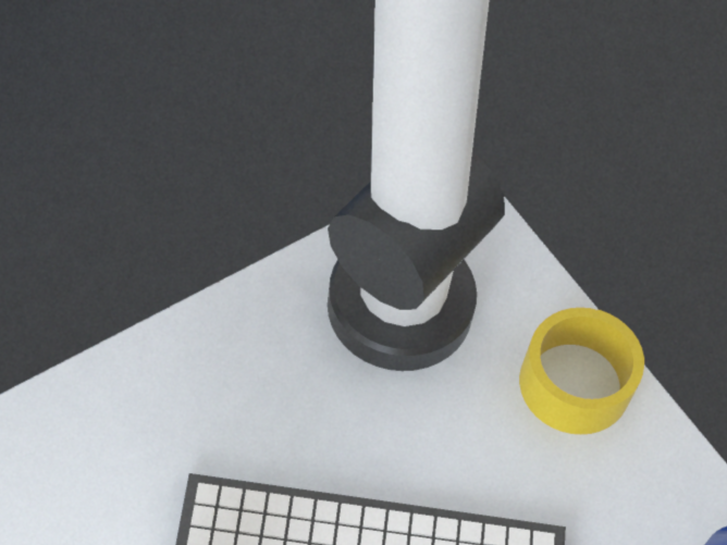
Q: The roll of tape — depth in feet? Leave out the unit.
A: 4.1
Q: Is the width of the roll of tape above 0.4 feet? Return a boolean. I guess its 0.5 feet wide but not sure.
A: false
